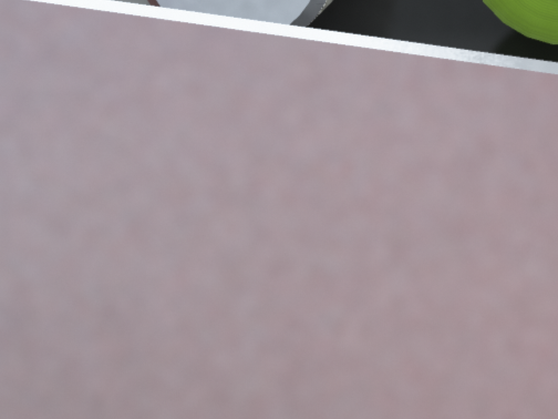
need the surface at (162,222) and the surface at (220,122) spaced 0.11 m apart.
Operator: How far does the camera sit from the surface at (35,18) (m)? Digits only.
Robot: 0.666
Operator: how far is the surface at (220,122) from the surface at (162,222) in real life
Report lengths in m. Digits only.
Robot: 0.038
